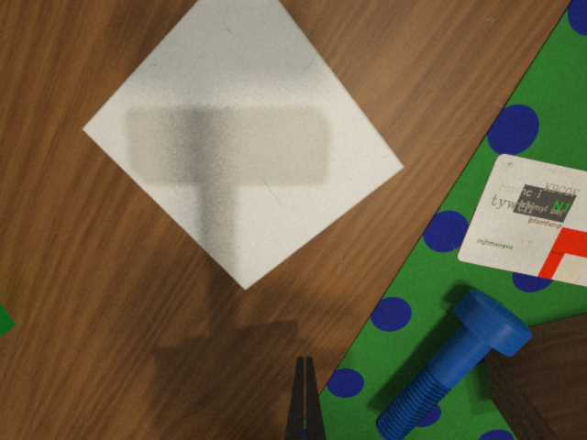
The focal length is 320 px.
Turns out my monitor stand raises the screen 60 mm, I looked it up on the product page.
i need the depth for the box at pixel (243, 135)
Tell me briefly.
Maybe 119 mm.

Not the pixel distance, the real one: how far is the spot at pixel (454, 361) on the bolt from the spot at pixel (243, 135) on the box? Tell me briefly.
~144 mm

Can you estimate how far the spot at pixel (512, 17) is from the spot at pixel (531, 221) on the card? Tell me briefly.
Around 89 mm, point to point.

